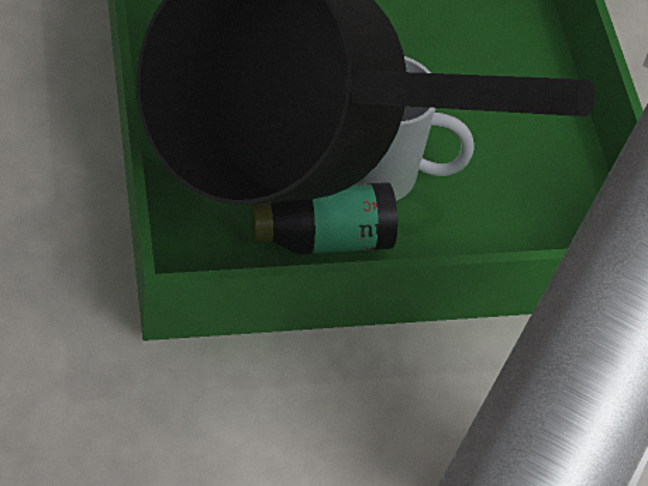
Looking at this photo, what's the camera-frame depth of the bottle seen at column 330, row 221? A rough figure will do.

Around 111 cm.

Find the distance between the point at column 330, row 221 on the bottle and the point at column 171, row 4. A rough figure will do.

I'd say 20 cm.

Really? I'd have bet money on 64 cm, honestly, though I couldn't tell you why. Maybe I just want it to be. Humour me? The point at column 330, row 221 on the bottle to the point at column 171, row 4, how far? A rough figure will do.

The distance is about 20 cm.

